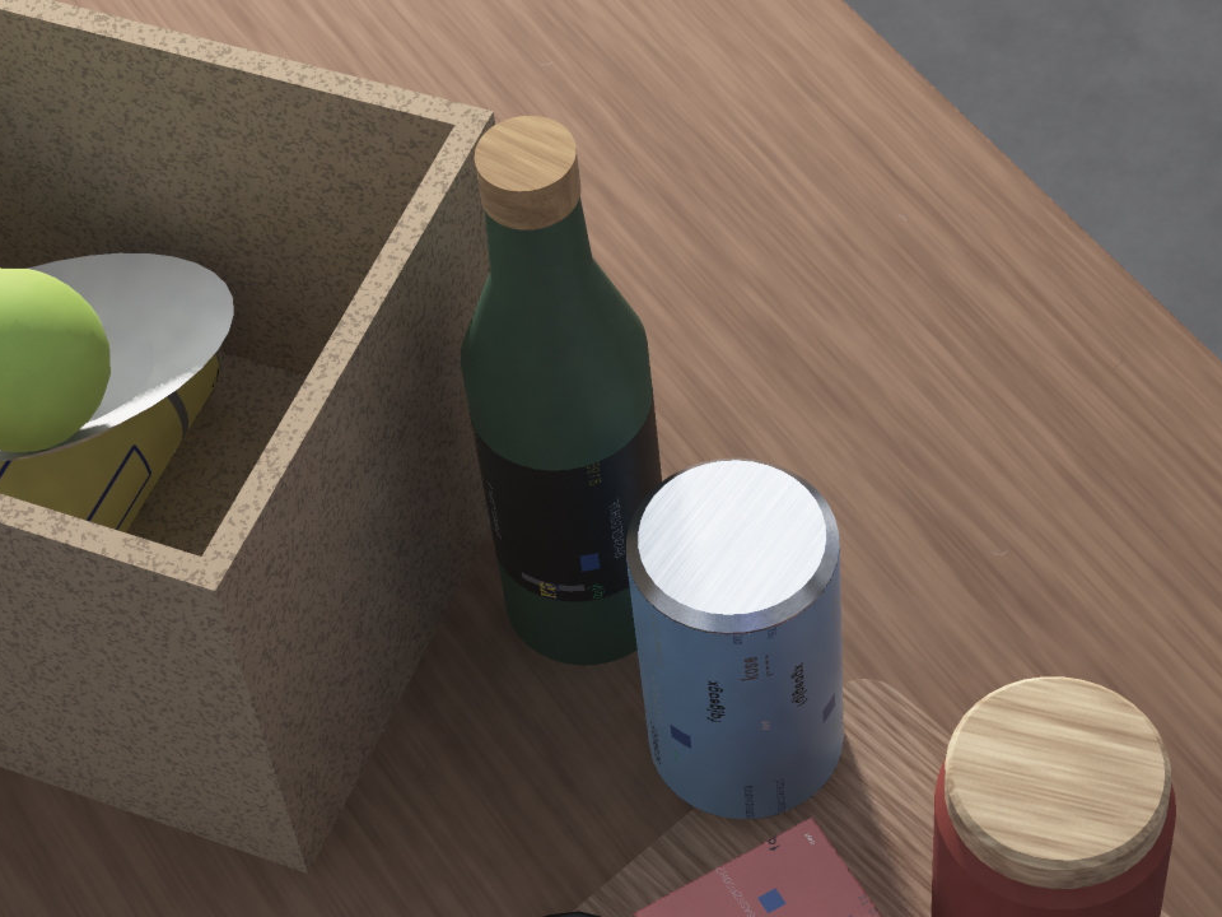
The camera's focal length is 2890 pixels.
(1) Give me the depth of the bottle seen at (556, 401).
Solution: 89.7 cm.
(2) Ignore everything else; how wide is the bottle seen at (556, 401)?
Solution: The bottle seen at (556, 401): about 5.8 cm.
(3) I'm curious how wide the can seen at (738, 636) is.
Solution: 6.4 cm or so.
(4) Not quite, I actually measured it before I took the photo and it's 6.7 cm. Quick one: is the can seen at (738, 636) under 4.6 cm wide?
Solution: no
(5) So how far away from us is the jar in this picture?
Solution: 84.9 cm.
